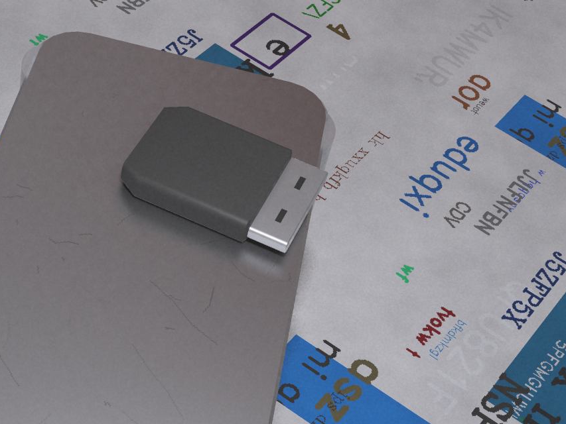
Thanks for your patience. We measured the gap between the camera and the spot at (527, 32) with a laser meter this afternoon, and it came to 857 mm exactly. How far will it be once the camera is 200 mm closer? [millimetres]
657 mm.
